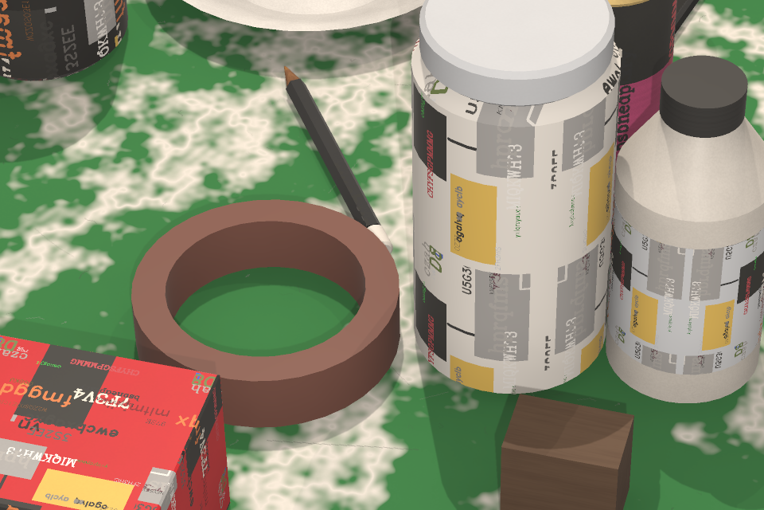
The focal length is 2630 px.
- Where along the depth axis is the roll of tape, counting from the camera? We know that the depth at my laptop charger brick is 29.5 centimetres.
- Approx. 103.1 centimetres.
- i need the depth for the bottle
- Approx. 92.6 centimetres.
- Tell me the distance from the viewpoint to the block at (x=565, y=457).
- Approx. 90.8 centimetres.
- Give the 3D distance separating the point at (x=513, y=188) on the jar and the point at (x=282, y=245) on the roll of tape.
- Approx. 14.9 centimetres.
